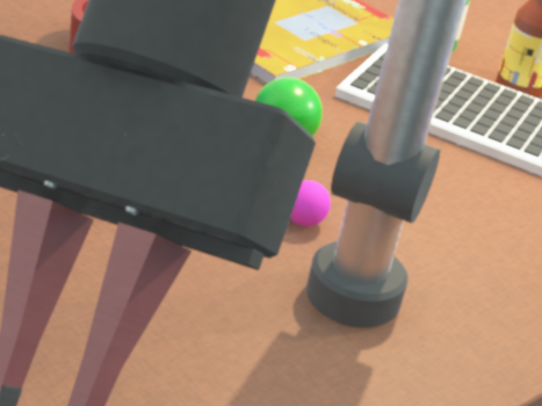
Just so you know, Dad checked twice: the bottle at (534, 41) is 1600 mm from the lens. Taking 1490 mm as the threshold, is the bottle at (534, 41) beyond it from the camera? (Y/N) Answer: Y
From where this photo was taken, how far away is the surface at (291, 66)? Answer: 1579 mm
